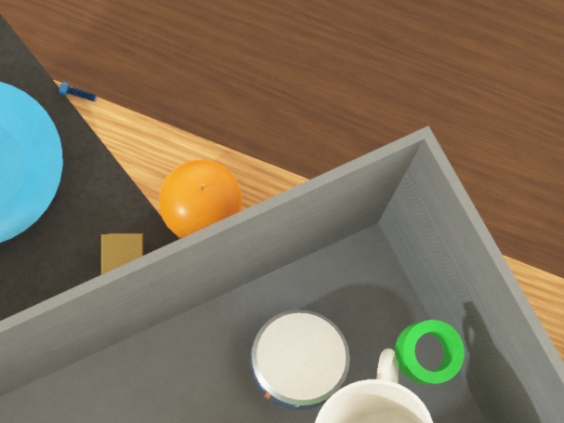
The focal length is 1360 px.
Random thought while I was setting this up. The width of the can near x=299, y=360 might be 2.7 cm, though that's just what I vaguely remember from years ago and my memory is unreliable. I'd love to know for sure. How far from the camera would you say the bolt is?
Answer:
128.3 cm
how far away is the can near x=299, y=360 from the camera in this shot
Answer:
117.7 cm
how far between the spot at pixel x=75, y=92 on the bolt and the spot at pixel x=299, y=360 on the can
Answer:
33.2 cm
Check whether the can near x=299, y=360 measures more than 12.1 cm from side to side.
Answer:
No
